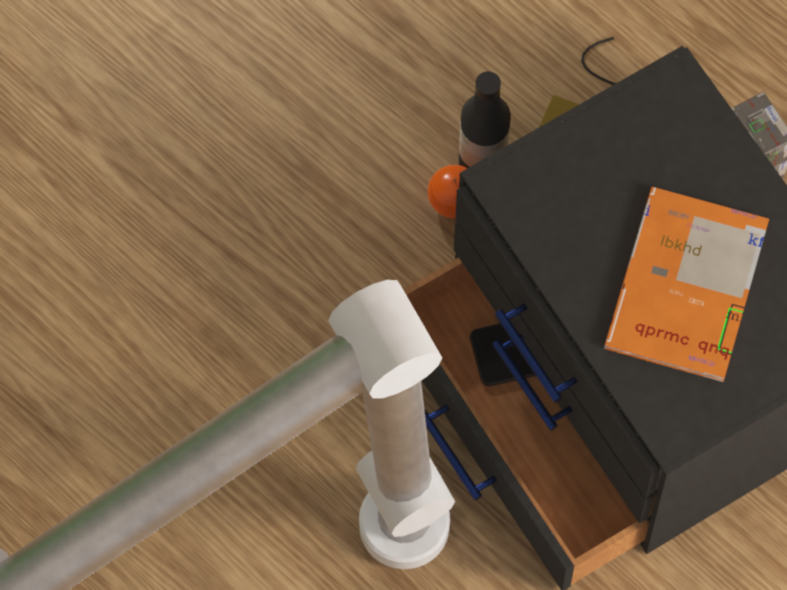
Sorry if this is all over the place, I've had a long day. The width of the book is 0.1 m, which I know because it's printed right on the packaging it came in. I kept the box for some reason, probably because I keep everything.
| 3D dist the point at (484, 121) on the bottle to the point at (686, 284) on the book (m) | 0.28 |
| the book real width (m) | 0.1 |
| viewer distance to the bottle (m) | 2.89 |
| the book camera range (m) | 2.72 |
